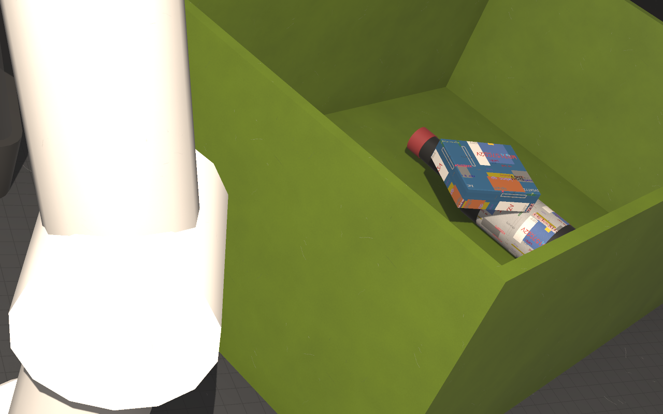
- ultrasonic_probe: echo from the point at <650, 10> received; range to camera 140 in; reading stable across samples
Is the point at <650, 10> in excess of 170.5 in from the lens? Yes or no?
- no
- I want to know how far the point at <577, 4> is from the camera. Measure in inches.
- 35 in
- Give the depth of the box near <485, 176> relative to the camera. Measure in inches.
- 29.4 in
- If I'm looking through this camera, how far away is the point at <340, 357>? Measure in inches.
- 21 in
